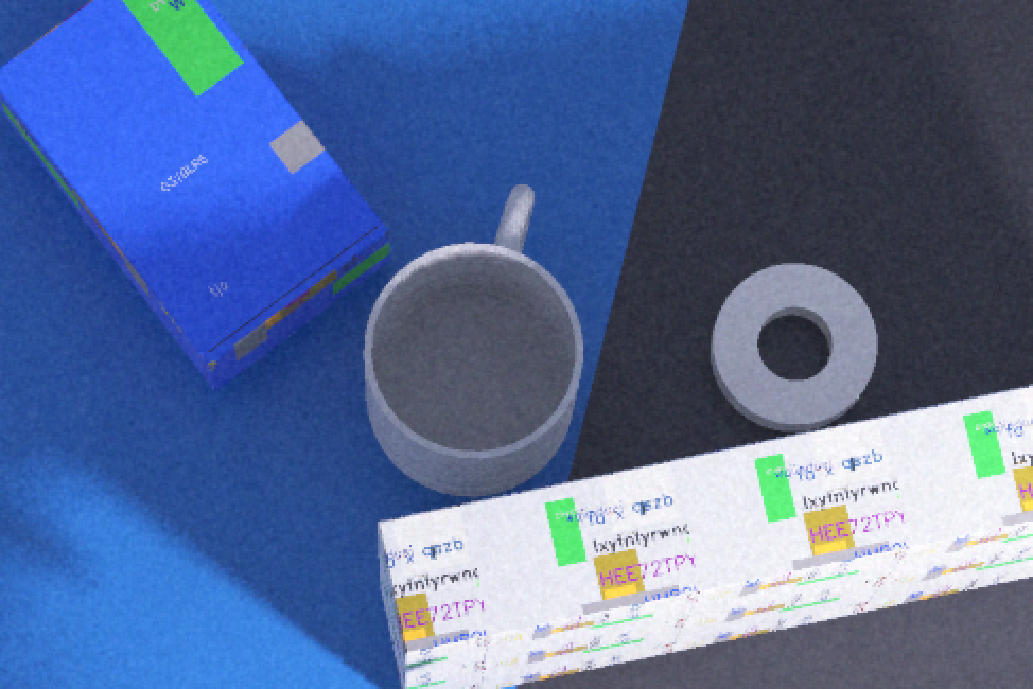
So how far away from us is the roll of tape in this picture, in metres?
approx. 1.95 m
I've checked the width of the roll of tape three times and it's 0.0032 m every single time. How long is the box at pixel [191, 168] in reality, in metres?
approx. 0.16 m
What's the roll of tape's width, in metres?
Roughly 0.07 m. The 0.0032 m figure must have the wrong number or unit.
